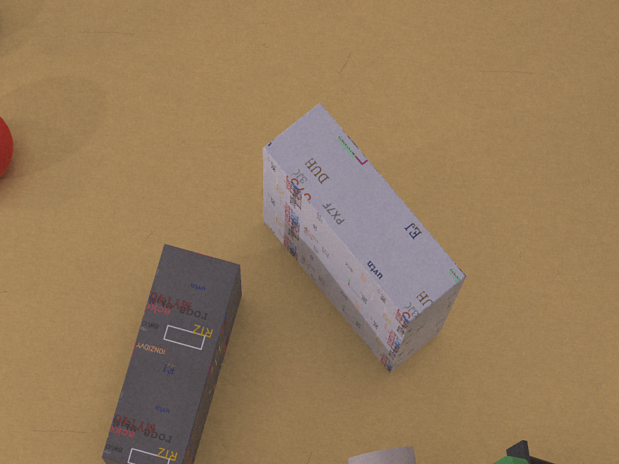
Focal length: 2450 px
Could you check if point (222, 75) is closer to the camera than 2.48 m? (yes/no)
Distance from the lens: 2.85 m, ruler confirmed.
No
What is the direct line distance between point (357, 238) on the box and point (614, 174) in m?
0.51 m
